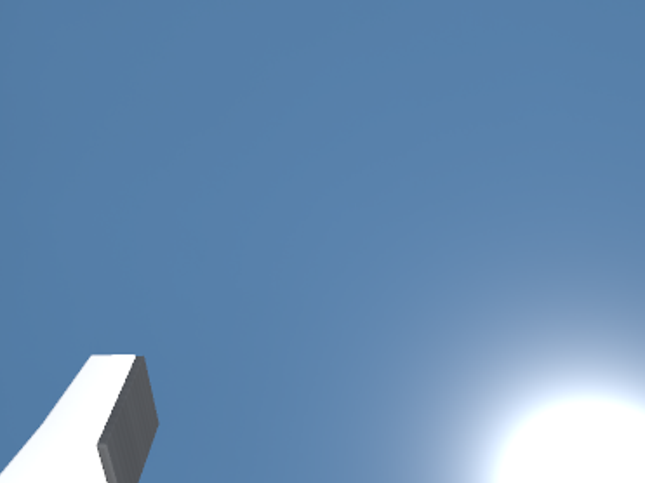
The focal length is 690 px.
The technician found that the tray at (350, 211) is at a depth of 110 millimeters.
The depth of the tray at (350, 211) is 110 millimeters.
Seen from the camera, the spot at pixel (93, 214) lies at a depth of 113 millimeters.
